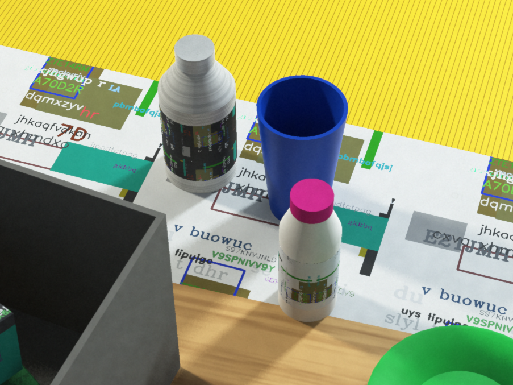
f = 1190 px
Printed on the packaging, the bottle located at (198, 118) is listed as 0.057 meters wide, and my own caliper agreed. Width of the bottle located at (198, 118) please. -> 0.057 meters
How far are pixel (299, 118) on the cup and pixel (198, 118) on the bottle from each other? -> 0.078 meters
